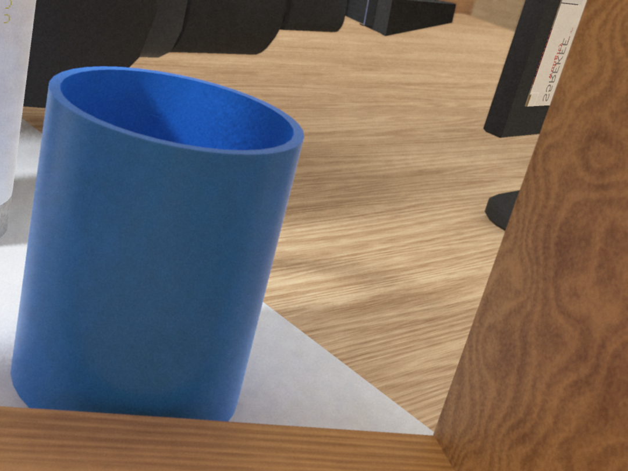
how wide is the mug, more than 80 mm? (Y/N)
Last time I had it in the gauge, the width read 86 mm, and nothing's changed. Y
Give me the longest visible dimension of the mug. 133 mm
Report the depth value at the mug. 306 mm
